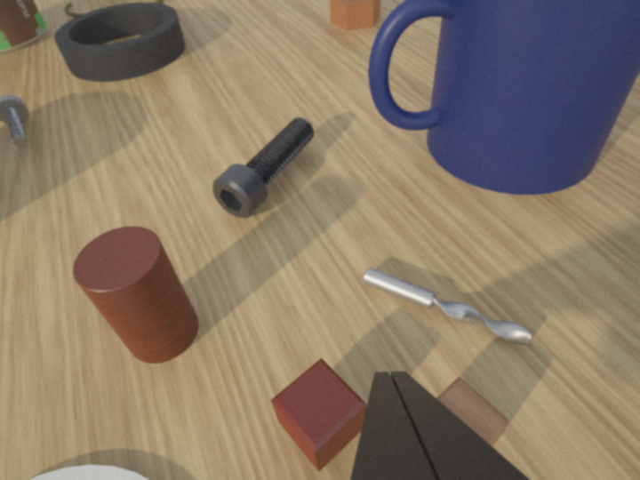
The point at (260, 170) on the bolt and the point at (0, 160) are 0.179 m apart.
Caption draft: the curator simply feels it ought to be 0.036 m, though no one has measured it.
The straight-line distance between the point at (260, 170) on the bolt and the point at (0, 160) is 0.179 m.
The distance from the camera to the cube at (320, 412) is 0.134 m.
